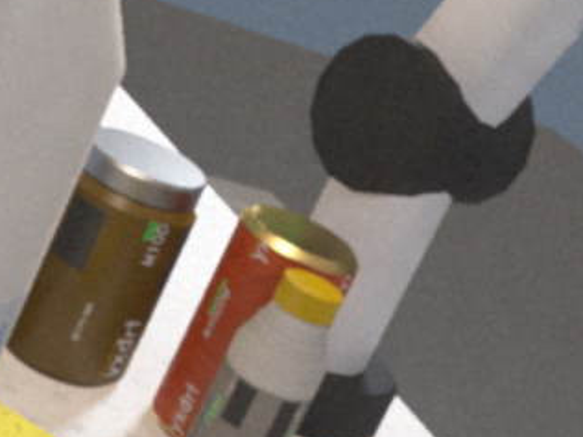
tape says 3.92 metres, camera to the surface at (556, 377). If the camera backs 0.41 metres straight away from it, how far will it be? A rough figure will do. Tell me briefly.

That comes to 4.33 metres.

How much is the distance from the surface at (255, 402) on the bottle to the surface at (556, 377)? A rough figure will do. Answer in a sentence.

In the real scene, the surface at (255, 402) on the bottle and the surface at (556, 377) are separated by 3.23 metres, point to point.

